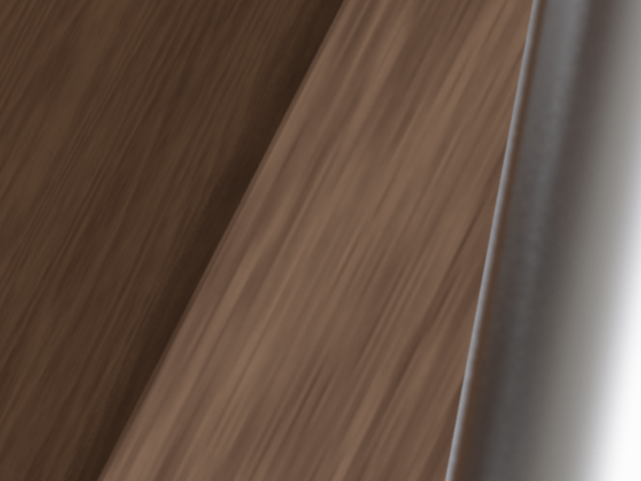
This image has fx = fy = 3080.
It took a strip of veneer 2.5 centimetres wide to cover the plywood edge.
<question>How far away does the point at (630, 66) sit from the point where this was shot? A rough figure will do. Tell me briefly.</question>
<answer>Looks like 61 centimetres.</answer>
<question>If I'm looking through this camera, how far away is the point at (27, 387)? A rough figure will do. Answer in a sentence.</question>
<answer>The camera is 182 centimetres from the point at (27, 387).</answer>
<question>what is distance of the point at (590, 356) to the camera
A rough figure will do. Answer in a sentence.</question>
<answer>It's roughly 59 centimetres from the lens.</answer>
